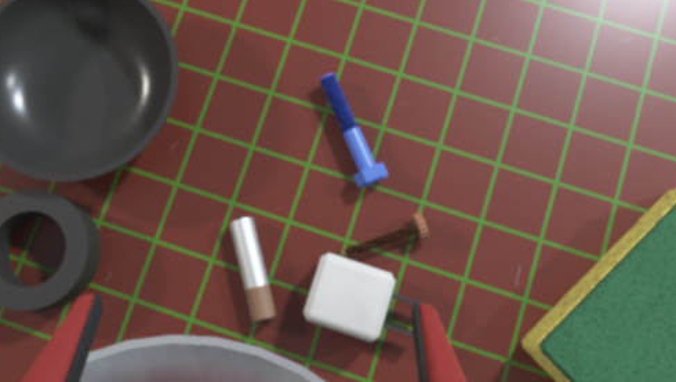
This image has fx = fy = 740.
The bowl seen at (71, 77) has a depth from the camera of 13.2 inches.
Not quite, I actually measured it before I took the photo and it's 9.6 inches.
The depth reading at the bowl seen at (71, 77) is 9.6 inches.
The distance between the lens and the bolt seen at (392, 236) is 9.3 inches.
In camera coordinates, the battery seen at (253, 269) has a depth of 9.1 inches.
